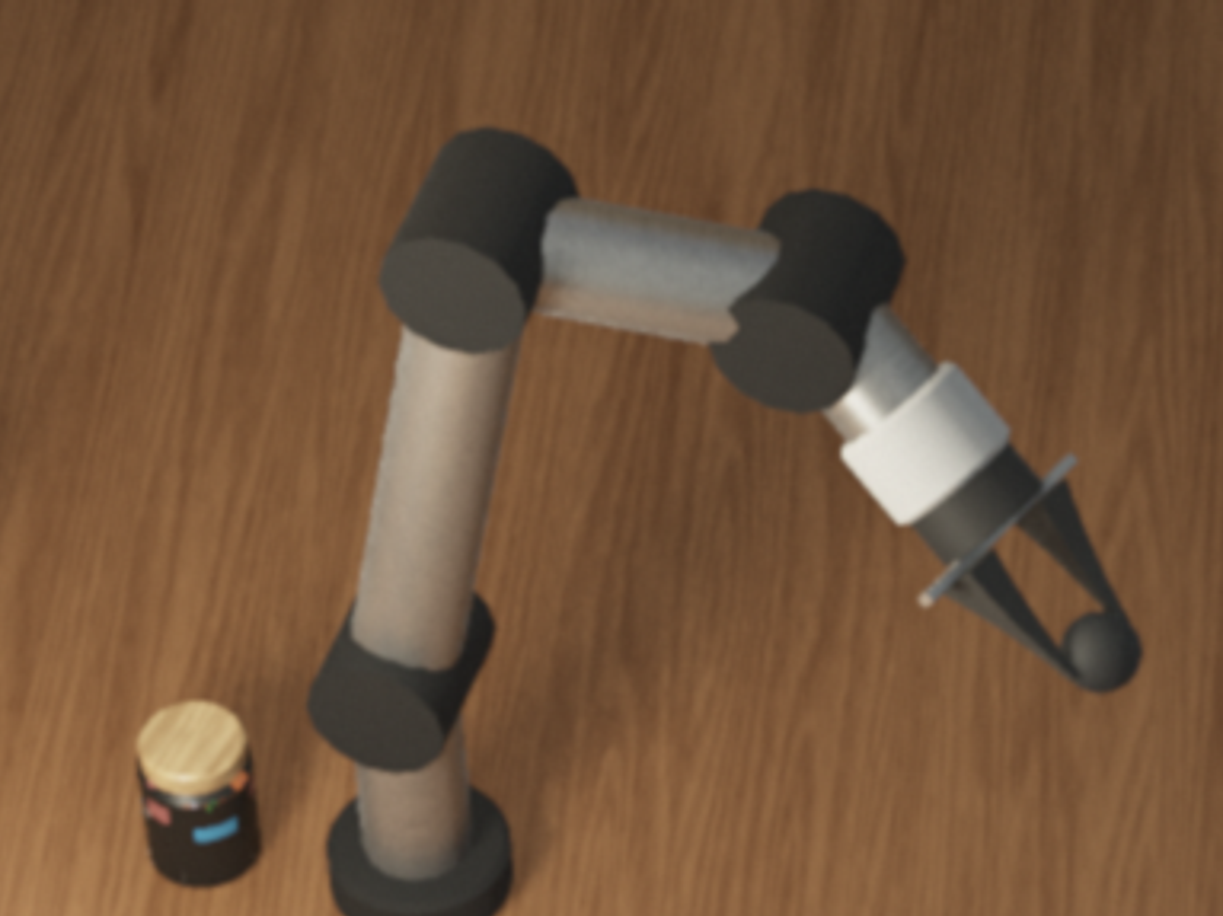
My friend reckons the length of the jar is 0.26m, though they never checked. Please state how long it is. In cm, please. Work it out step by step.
Distance ~ 420.6 cm
Edges: (187, 703), (210, 886)
Span in pixels = sqrt((210 - 187)**2 + (886 - 703)**2) = 184 px
Focal length ~ 7600 px
Physical span = distance * span in pixels / focal length = 420.6 * 184 / 7600 = 10.2 cm
